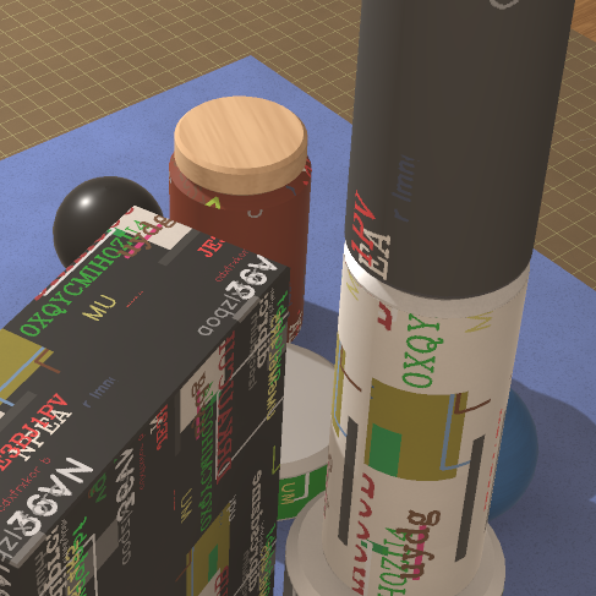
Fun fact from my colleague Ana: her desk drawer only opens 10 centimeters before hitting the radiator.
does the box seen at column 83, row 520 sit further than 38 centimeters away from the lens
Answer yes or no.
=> yes
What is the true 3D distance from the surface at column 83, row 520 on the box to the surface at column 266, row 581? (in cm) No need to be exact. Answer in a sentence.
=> They're about 18 centimeters apart.
